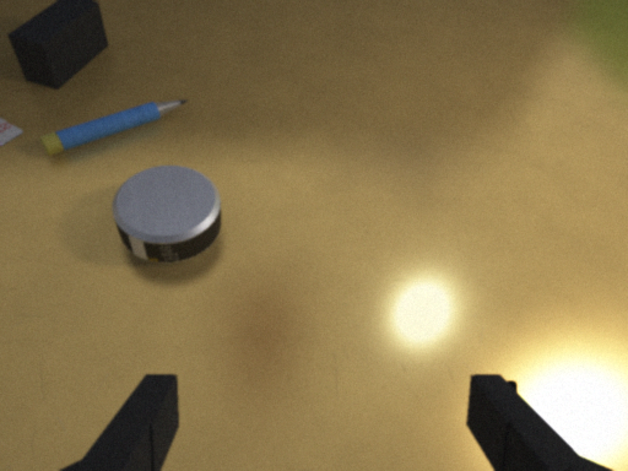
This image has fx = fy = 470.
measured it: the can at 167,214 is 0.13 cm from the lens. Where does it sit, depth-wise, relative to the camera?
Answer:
That 0.13 cm doesn't fit this picture. I'd estimate 37.2 cm.
